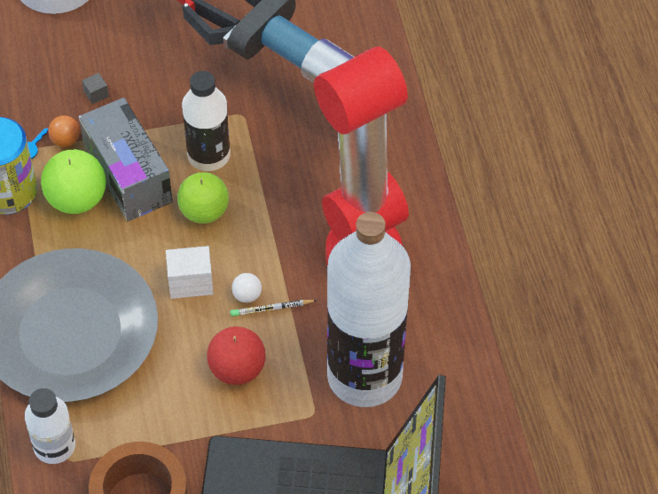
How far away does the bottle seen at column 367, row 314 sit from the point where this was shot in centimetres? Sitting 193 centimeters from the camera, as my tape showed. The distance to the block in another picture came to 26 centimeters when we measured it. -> 193
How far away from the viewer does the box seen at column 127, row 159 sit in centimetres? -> 221
